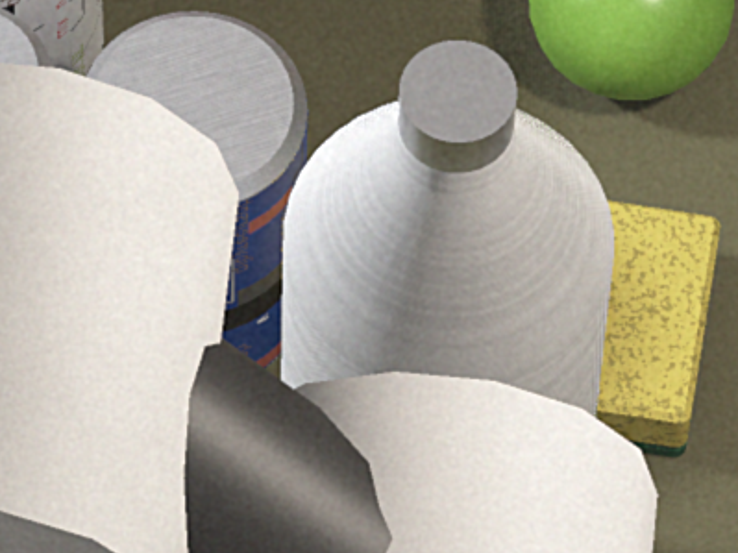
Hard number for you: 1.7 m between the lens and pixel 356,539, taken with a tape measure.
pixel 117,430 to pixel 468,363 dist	0.51 m
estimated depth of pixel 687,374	2.46 m
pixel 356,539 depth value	1.7 m
